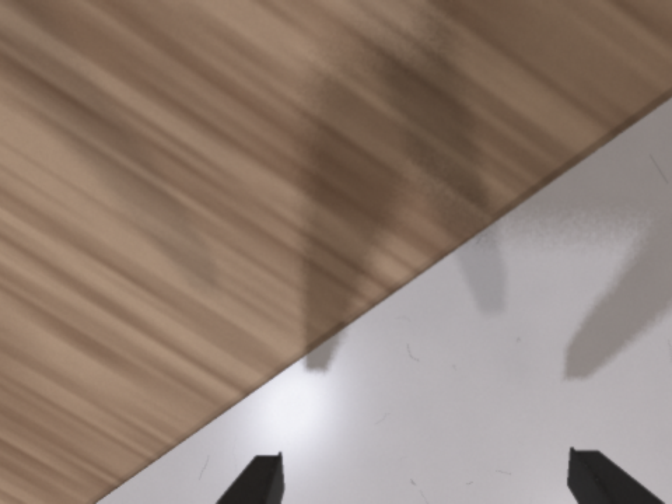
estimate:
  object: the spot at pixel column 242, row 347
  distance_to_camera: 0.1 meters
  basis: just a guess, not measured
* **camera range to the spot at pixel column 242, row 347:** 0.115 meters
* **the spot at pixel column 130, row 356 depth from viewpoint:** 0.12 meters
